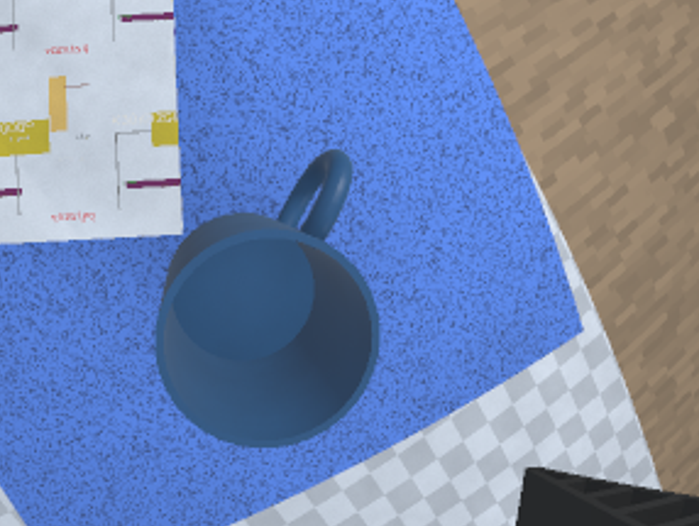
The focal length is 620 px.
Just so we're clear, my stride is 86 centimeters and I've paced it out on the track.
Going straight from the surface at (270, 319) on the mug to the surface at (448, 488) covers 15 centimeters.
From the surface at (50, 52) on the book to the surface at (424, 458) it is 29 centimeters.
